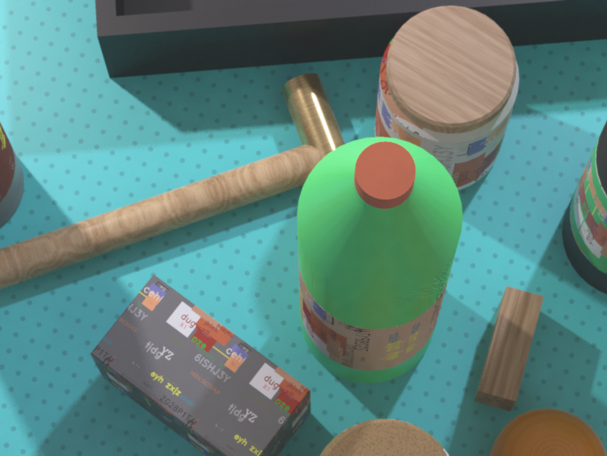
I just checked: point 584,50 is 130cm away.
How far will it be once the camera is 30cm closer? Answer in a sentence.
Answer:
Going by the figure you gave, it's 100cm.
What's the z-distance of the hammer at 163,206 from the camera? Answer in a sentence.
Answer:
The camera is 124.3cm from the hammer at 163,206.
